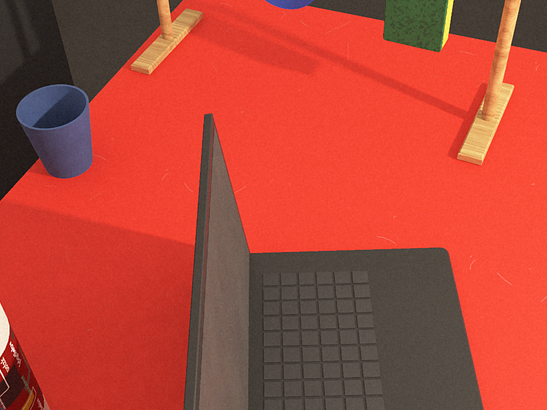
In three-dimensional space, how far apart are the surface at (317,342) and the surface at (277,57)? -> The distance is about 501 mm.
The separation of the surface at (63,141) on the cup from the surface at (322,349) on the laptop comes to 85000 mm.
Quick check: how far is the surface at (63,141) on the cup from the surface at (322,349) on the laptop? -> About 395 mm, going by the photo. Is 85000 mm a typo?
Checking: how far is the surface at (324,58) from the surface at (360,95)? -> My estimate is 99 mm.
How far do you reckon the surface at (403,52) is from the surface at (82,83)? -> approx 1373 mm
